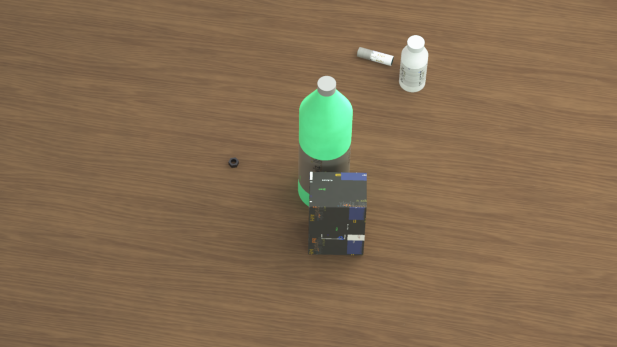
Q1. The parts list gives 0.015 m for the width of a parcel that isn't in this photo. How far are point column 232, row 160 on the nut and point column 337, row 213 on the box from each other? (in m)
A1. 0.29 m

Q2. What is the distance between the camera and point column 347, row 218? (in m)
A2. 3.12 m

